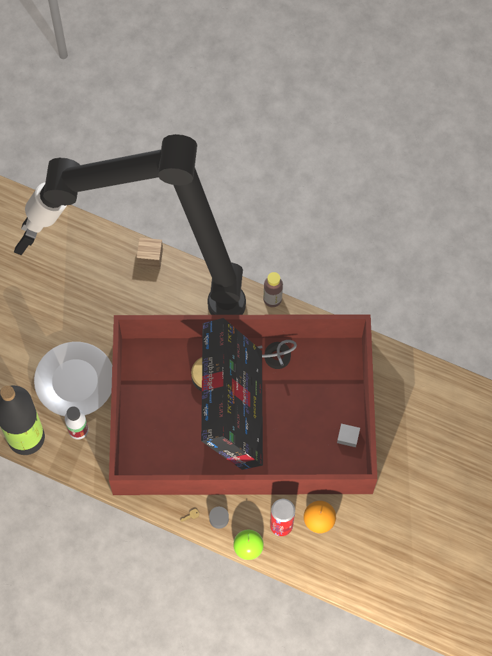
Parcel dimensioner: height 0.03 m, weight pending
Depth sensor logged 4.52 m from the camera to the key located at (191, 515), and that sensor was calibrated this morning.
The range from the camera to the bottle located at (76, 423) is 4.5 m.
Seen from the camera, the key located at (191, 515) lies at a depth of 4.52 m.
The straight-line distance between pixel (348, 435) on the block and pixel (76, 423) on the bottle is 0.84 m.
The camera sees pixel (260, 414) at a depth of 4.56 m.
